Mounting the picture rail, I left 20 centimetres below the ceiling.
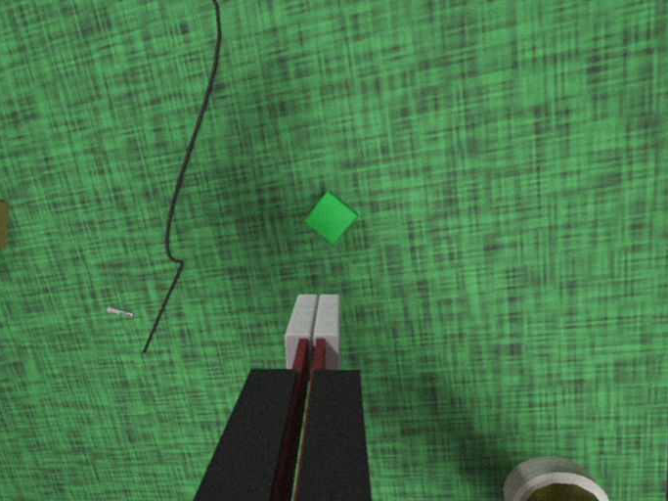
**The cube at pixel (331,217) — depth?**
23 centimetres

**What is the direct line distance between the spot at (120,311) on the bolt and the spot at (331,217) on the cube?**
27 centimetres

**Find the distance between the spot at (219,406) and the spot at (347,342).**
17 centimetres

